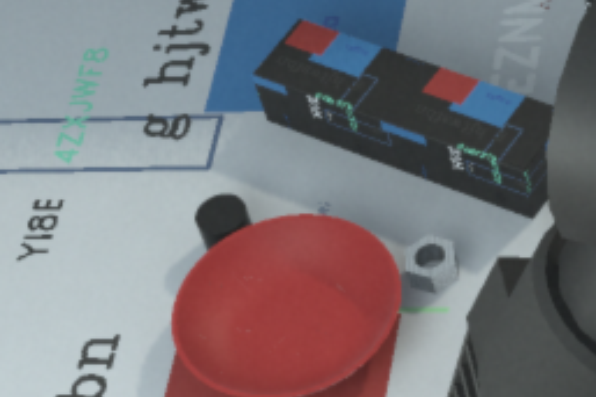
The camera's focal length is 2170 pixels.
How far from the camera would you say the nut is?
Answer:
112cm.
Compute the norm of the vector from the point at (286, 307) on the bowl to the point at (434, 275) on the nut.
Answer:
8.1cm.
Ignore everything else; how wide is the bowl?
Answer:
12.1cm.
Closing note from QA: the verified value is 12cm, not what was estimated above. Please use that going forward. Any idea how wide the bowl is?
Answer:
12cm.
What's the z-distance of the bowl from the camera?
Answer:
113cm.
